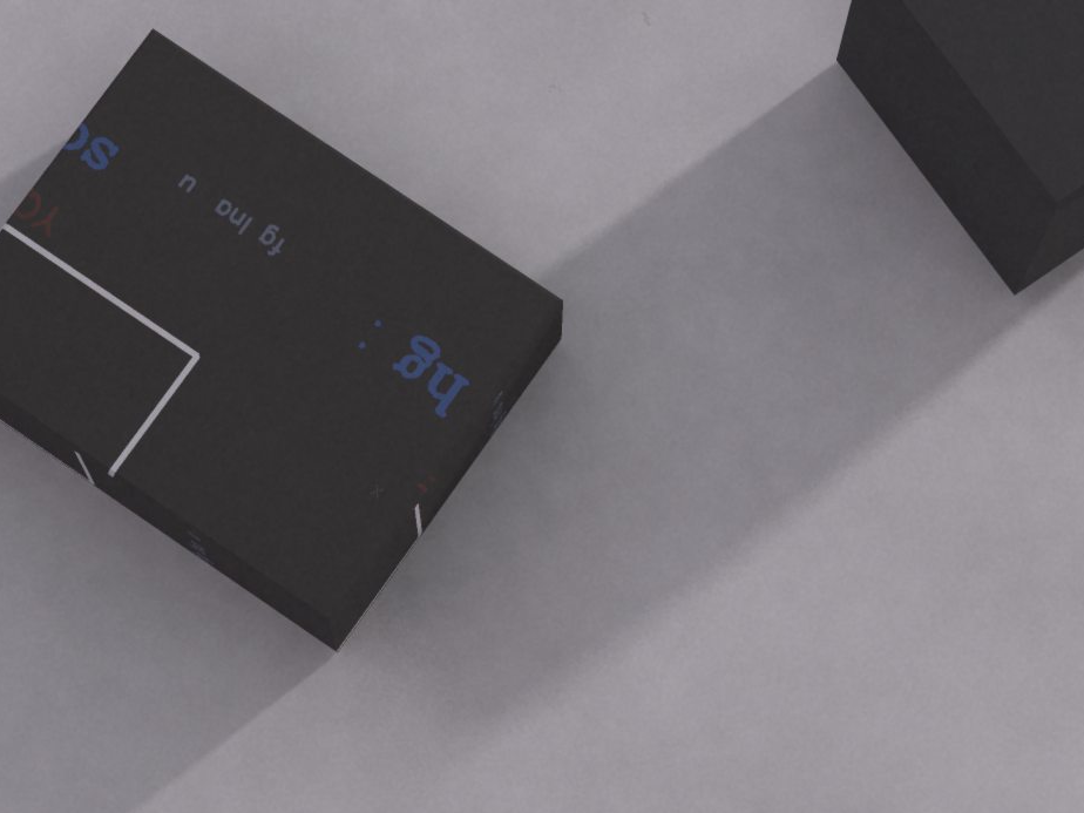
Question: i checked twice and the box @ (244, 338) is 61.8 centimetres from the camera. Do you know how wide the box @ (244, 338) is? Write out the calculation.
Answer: Distance from the camera = 61.8 cm (given)
Edge pixels: (32, 189), (458, 482)
Size in the image = sqrt((458 - 32)**2 + (482 - 189)**2) = 517 px
Focal length ~ 3530 px
Physical size = distance from the camera * size in the image / focal length = 61.8 * 517 / 3530 = 9.1 cm
